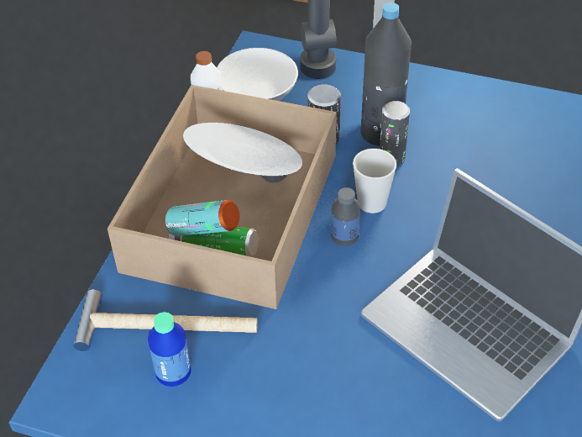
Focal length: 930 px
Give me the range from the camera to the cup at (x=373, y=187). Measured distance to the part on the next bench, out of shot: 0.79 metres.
1.72 metres
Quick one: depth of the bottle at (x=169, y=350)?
1.46 metres
